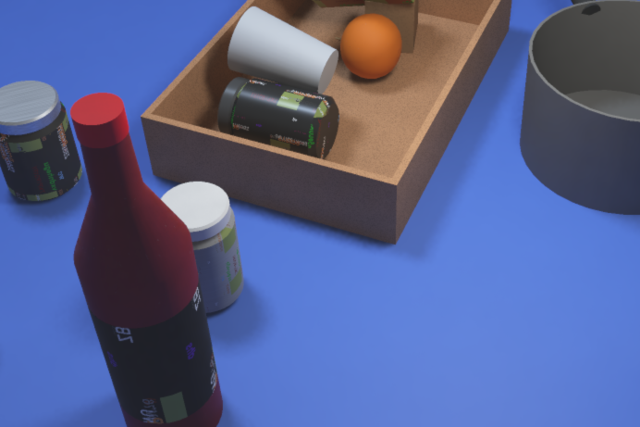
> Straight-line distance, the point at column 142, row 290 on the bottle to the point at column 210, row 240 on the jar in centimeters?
16.8cm.
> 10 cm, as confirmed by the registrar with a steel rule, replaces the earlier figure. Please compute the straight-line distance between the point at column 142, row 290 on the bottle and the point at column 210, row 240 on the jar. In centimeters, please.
10cm.
